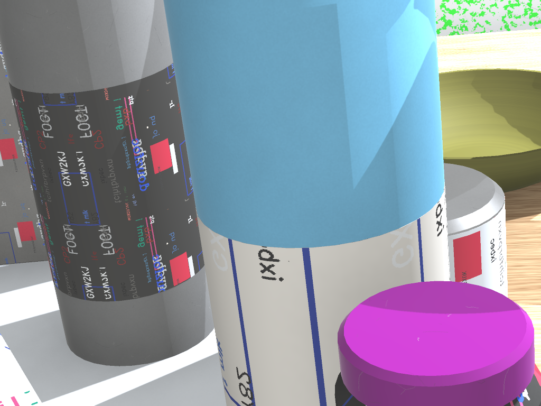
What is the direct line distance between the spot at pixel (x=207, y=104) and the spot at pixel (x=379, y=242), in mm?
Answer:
70
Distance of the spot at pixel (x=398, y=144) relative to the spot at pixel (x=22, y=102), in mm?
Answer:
260
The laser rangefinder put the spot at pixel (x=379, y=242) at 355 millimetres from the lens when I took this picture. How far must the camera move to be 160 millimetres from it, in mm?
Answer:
195
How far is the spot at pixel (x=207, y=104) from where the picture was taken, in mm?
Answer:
346
